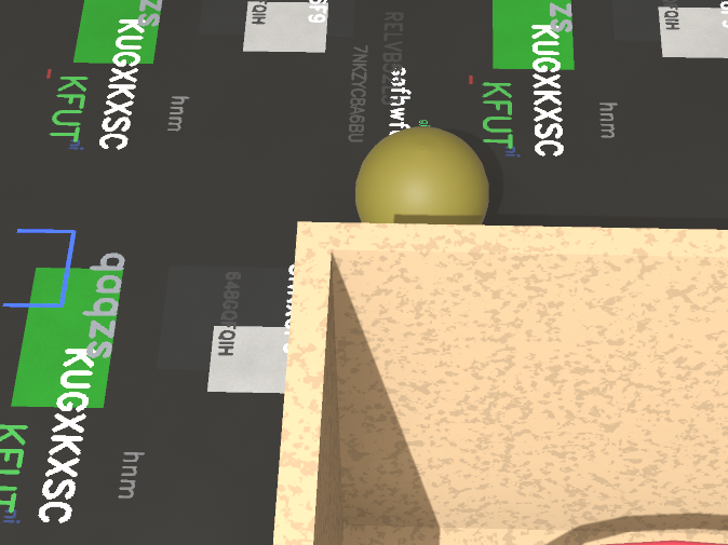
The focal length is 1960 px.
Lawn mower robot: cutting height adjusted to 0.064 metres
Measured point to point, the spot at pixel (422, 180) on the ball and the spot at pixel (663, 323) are 0.177 metres apart.
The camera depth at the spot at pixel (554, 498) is 0.736 metres.
